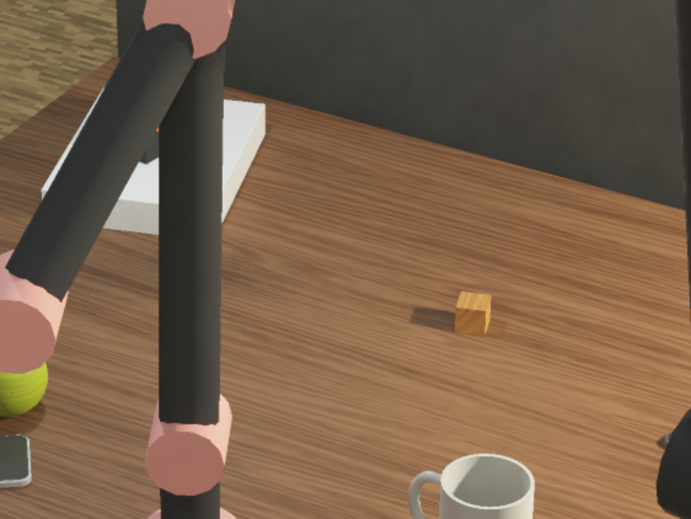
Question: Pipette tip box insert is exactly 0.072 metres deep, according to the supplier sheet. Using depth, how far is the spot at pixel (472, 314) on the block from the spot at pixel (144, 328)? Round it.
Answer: 0.3 metres

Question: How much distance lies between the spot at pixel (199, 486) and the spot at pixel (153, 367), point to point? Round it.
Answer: 0.4 metres

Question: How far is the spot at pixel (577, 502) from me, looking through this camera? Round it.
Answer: 2.5 metres

